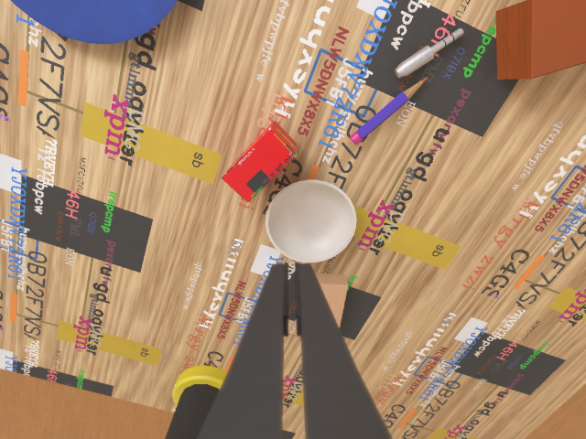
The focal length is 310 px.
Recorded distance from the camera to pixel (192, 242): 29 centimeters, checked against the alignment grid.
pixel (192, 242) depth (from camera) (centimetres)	29
